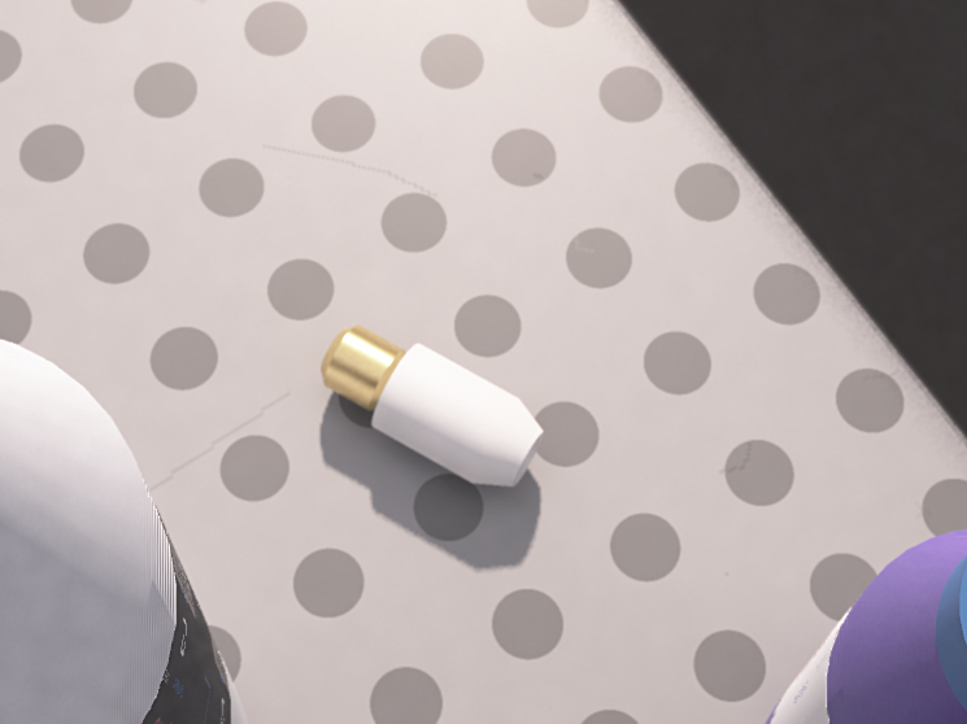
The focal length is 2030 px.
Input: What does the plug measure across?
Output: 0.7 inches
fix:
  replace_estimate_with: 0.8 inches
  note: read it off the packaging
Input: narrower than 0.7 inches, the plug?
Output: no
